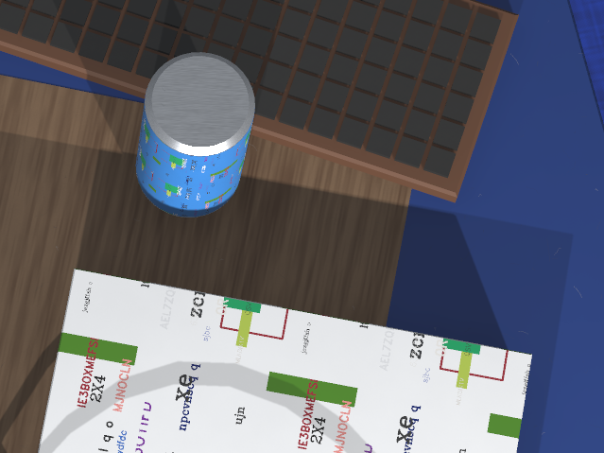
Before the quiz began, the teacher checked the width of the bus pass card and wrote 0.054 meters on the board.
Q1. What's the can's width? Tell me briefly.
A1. roughly 0.06 meters

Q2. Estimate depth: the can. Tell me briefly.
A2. Its depth is about 2.16 meters.

